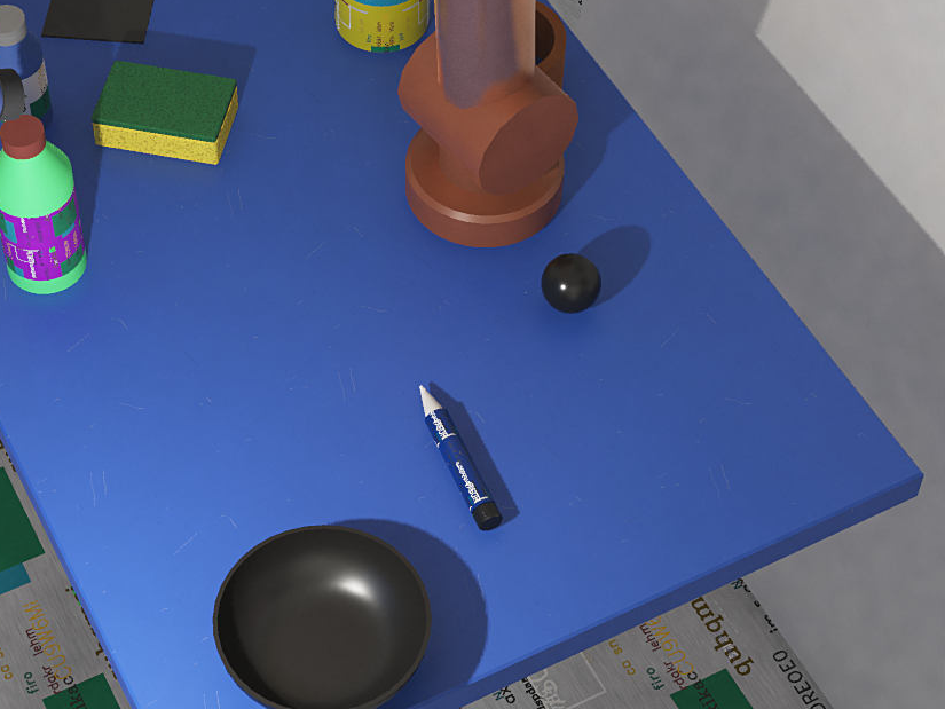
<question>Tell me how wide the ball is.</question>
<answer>0.04 metres</answer>
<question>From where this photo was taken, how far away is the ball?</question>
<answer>1.57 metres</answer>
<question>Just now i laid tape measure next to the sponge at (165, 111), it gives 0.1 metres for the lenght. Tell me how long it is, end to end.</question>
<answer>0.1 metres</answer>
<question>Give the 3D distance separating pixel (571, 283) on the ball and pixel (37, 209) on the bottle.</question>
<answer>0.37 metres</answer>
